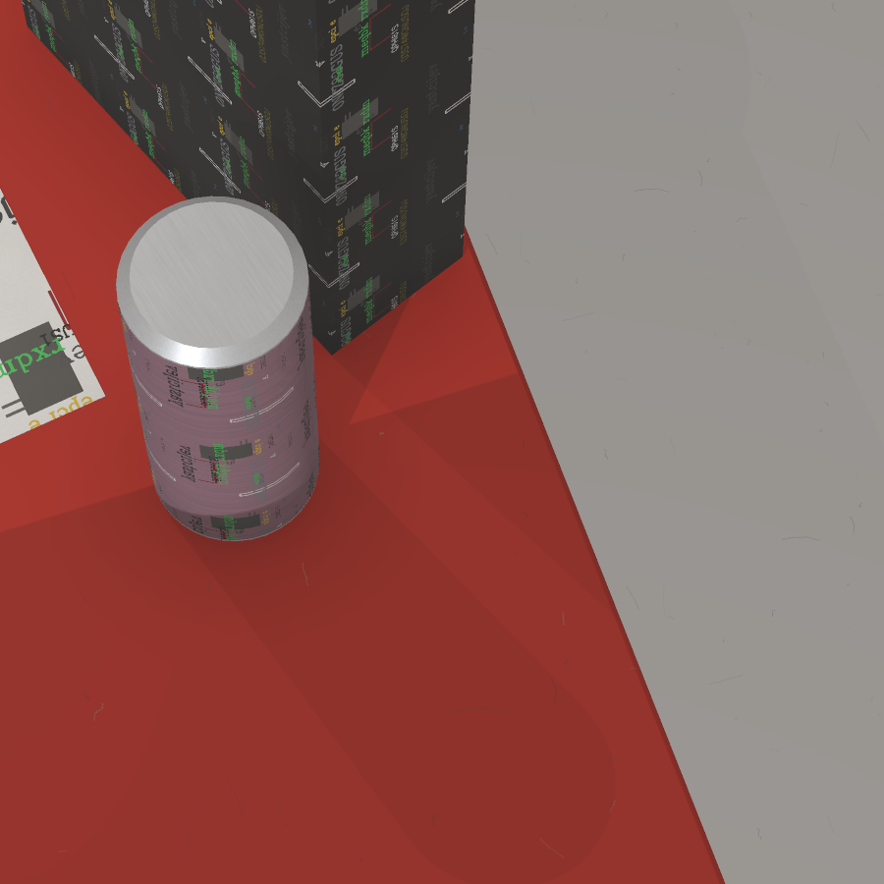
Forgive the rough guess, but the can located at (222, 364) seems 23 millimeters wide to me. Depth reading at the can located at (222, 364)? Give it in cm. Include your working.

Physical span ≈ 5.2 cm
Edges: (132, 374), (313, 363)
Span in the image = sqrt((313 - 132)^2 + (374 - 363)^2) = 181 px
Focal length ≈ 2830 px
Depth = focal length * physical span / span in the image = 2830 * 5.2 / 181 = 81.3 cm
